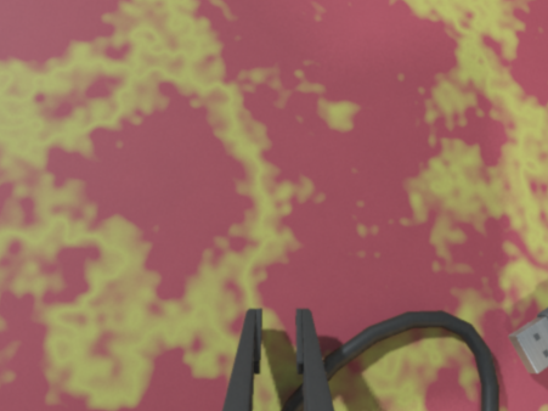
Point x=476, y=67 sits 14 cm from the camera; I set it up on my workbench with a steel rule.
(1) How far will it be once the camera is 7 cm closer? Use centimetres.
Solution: 7
